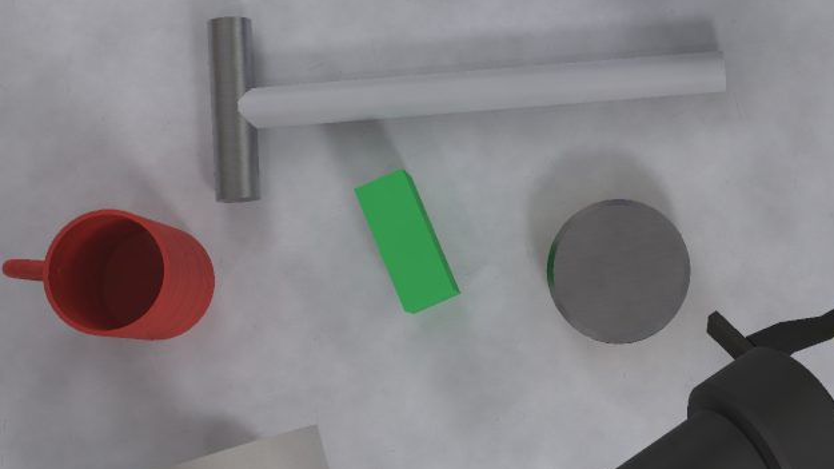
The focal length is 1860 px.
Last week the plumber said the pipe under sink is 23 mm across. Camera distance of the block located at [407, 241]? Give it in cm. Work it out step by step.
Real size ≈ 8.0 cm
Edge pixels: (380, 178), (433, 304)
Apparent size = √((433 - 380)² + (304 - 178)²) = 137 px
Depth = focal length · real size / apparent size = 1860 · 8.0 / 137 = 108.6 cm
